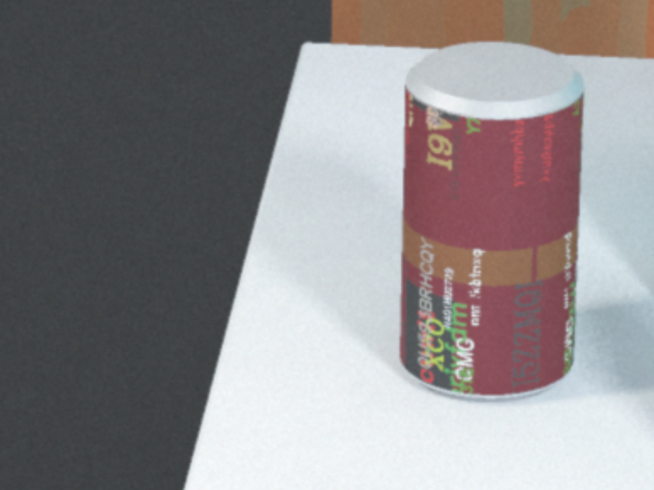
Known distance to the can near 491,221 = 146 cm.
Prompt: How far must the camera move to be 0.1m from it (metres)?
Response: 1.36m

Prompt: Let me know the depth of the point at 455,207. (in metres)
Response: 1.46m

